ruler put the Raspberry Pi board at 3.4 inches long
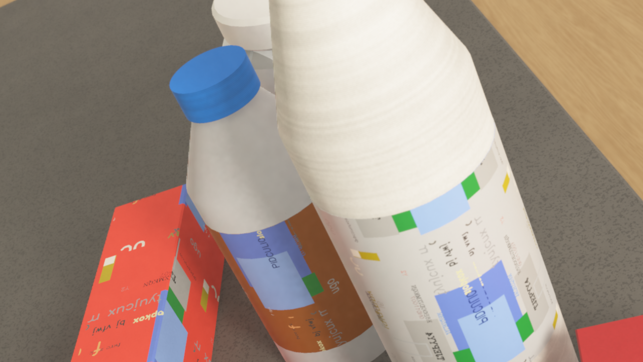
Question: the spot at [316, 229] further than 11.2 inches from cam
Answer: Yes.

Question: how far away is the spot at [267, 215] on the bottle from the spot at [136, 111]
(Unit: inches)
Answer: 13.5 inches.

